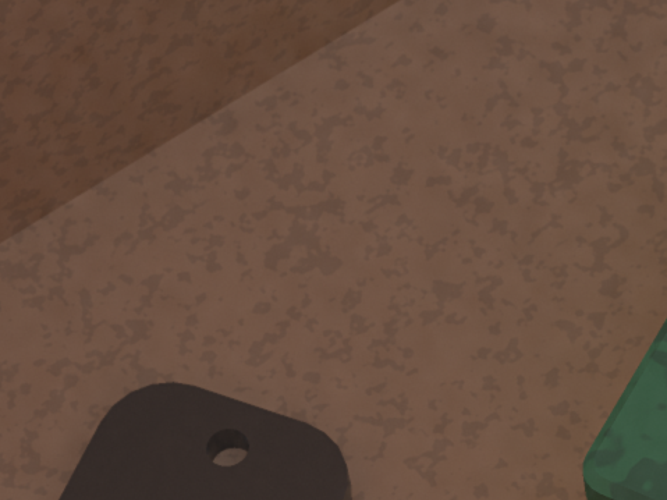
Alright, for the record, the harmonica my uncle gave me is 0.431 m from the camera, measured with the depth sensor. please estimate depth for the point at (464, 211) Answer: around 0.417 m
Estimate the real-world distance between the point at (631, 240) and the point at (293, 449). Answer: around 0.039 m
